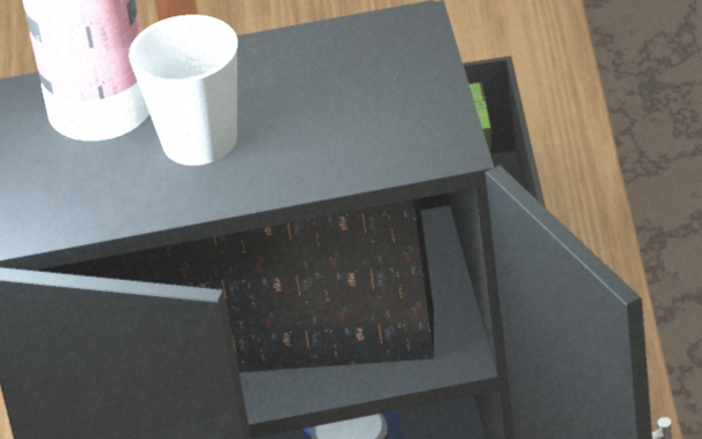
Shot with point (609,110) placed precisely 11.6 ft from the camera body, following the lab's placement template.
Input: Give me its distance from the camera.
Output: 11.6 ft.
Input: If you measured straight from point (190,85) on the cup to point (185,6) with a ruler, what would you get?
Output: 2.2 ft.
